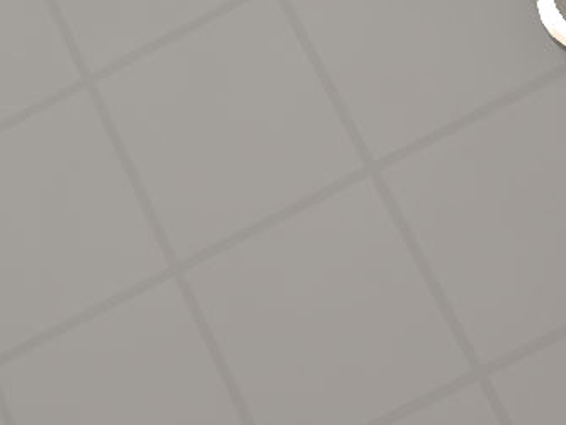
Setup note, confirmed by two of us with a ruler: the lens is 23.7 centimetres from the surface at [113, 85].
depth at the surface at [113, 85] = 23.7 centimetres.
